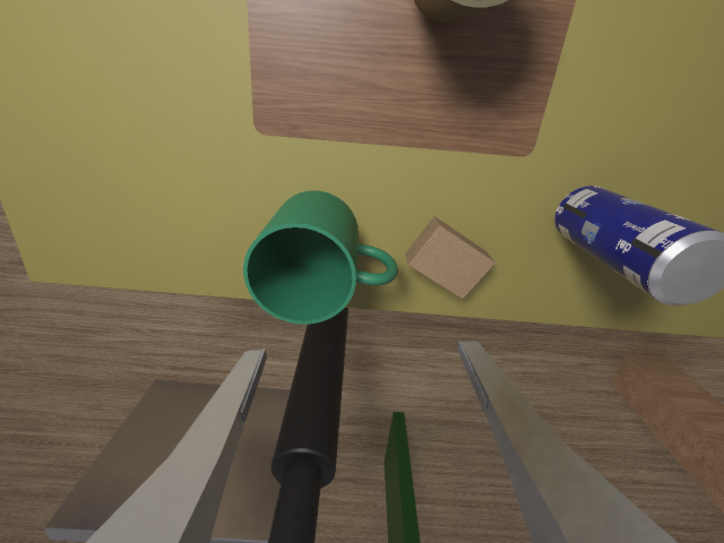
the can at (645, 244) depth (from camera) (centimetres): 23
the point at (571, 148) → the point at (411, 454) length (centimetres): 173
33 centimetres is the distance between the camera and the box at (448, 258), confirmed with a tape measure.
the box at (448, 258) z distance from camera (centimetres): 33
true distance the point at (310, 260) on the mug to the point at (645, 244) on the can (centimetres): 27
